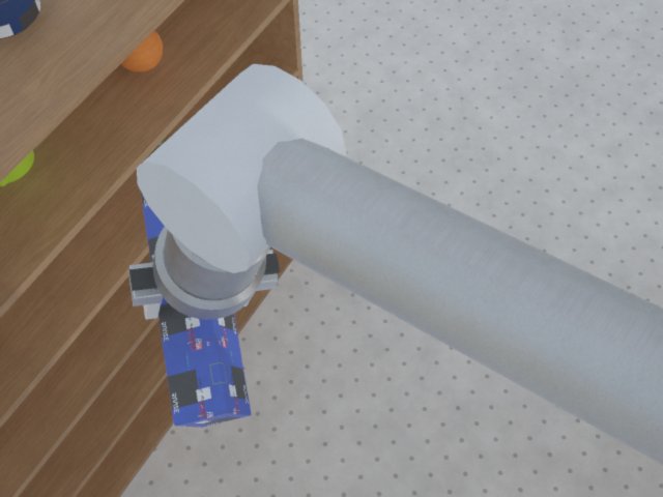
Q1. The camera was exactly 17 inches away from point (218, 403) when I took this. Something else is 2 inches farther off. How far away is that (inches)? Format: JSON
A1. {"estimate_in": 19}

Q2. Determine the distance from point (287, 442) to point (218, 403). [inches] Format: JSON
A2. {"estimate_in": 26}

